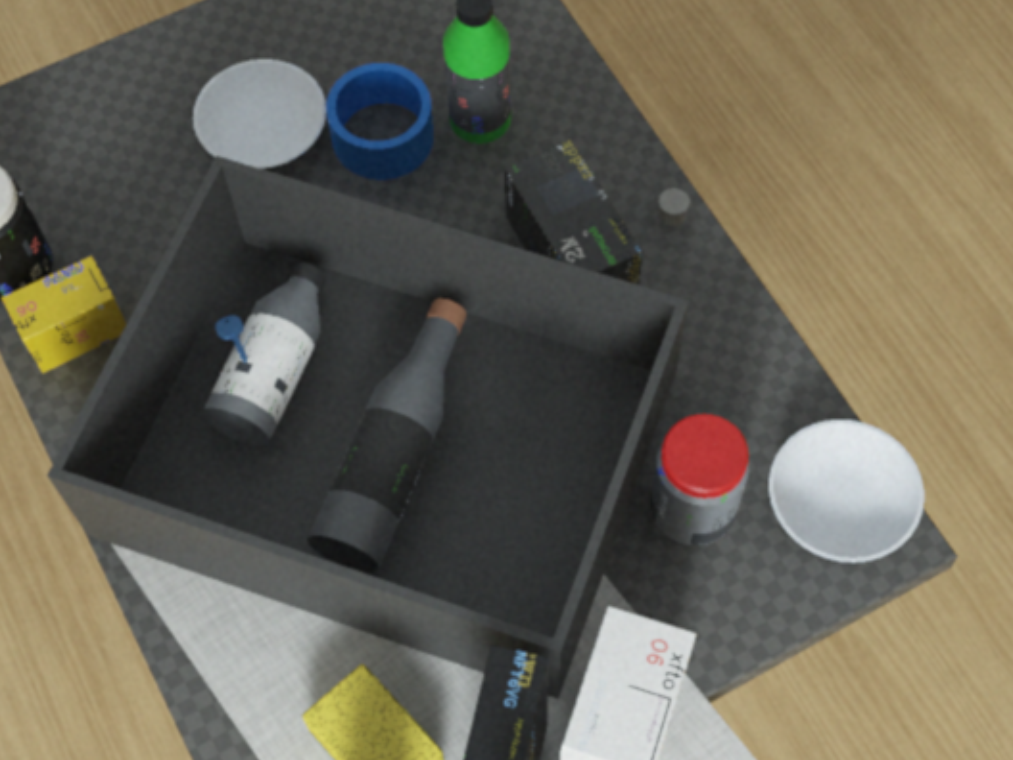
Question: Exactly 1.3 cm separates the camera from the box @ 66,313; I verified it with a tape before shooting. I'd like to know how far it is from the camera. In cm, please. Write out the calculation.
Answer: 1.3 cm can't be right, so I'll go by the picture.
Real size ≈ 7.8 cm
Edges: (22, 335), (110, 293)
Size in the image = √((110 − 22)² + (335 − 293)²) = 98 px
Focal length ≈ 1620 px
Distance from the camera = focal length × real size ÷ size in the image = 1620 × 7.8 ÷ 98 = 128.9 cm
